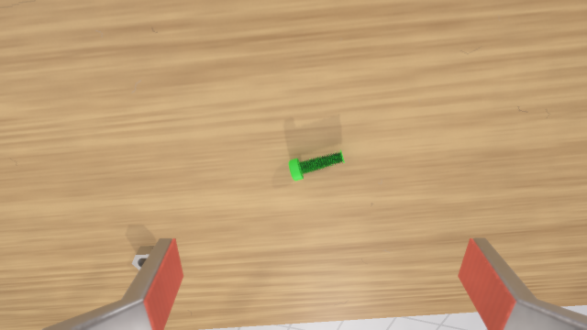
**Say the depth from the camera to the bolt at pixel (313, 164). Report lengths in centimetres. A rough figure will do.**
~19 cm

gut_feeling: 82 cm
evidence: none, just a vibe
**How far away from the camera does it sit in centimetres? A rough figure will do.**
~19 cm

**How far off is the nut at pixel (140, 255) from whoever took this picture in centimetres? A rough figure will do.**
~22 cm

